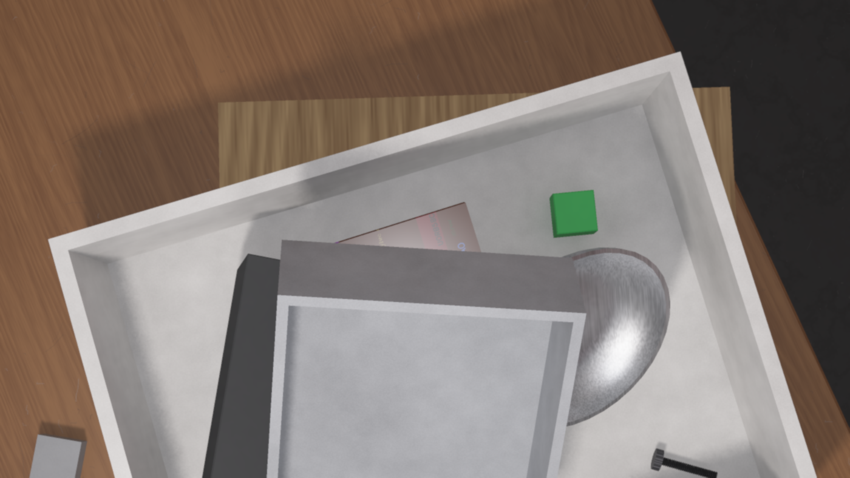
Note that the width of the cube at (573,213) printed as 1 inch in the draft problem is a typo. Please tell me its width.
1.2 inches
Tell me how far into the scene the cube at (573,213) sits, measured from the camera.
39.8 inches
